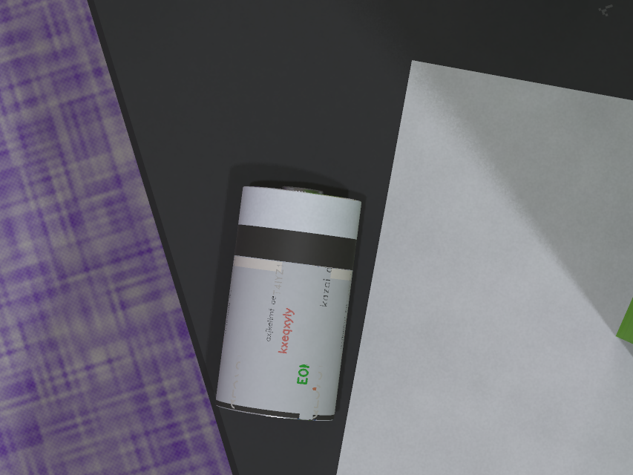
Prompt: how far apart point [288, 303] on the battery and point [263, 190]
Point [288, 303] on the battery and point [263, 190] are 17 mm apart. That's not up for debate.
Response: 17 mm

